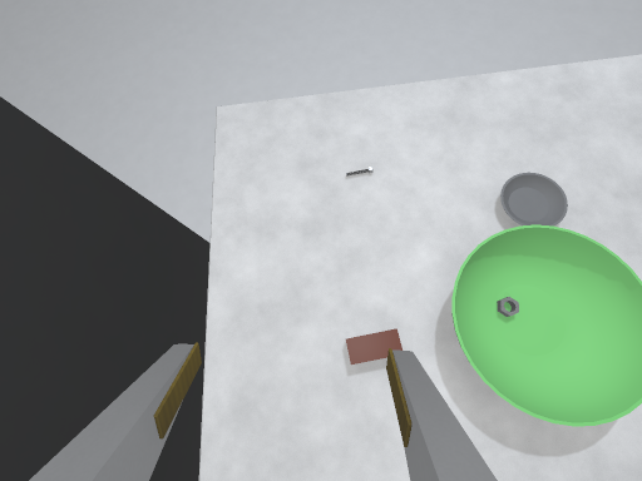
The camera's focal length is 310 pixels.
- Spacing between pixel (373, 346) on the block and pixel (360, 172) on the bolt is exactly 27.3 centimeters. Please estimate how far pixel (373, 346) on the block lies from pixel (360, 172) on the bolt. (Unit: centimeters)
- A straight line from pixel (373, 346) on the block to pixel (360, 172) on the bolt would be 27.3 cm long.
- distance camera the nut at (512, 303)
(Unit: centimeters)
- Relative to the camera, the nut at (512, 303) sits at a depth of 42.5 cm.
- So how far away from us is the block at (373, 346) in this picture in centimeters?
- The z-distance from the camera to the block at (373, 346) is 41.4 cm.
